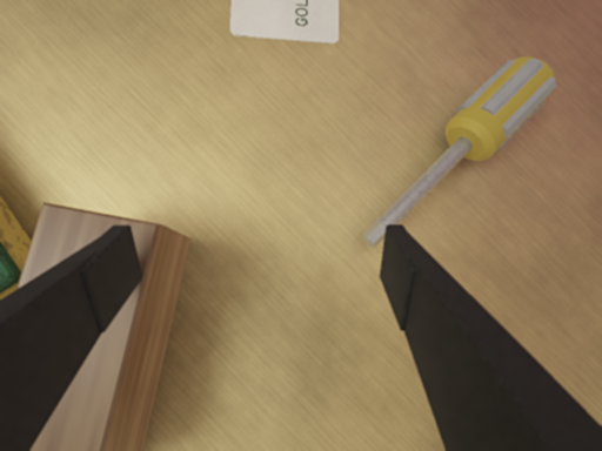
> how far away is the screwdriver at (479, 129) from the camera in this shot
0.146 meters
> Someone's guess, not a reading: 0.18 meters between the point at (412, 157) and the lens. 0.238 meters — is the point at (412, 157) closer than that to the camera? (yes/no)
yes
